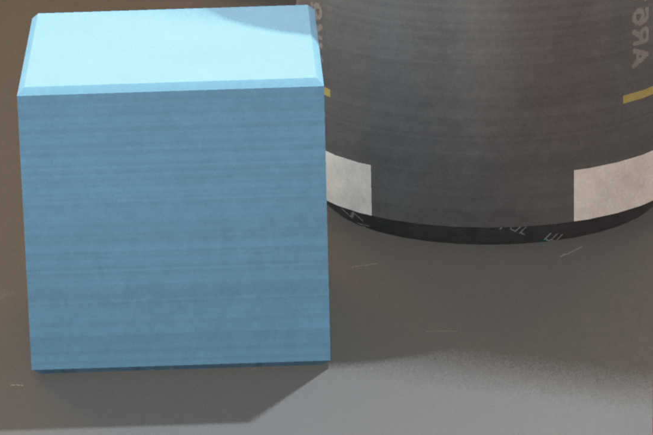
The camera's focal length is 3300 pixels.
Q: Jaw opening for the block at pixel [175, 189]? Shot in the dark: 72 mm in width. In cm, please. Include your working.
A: Distance ≈ 64.7 cm
Endpoints: (22, 194), (325, 184)
Size in pixels = √((325 - 22)² + (194 - 184)²) = 303 px
Real size = distance · size in pixels / focal length = 64.7 · 303 / 3300 = 5.9 cm
